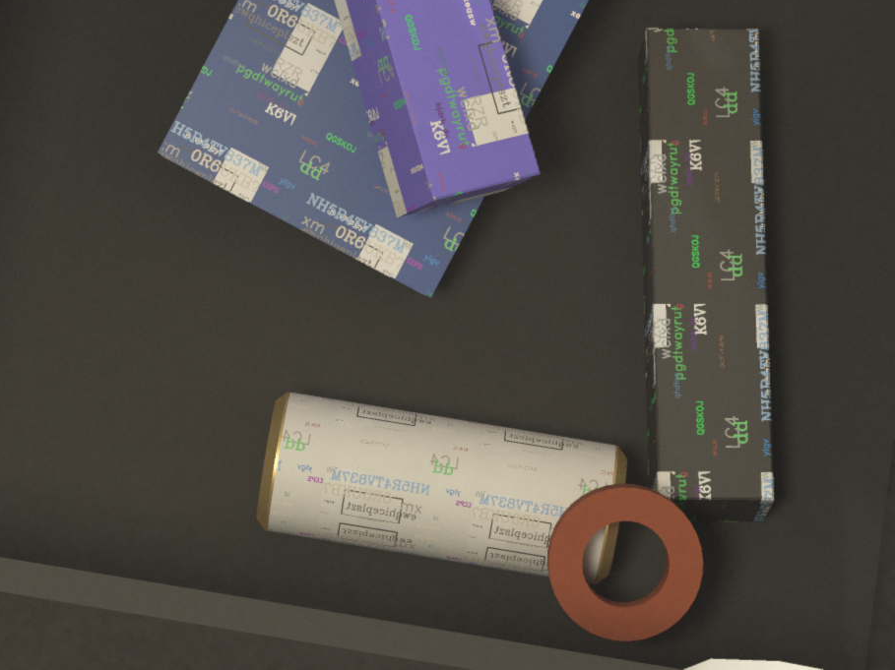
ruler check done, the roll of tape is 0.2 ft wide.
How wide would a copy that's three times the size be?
0.6 ft.
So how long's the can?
0.4 ft.
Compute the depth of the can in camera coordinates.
5.8 ft.
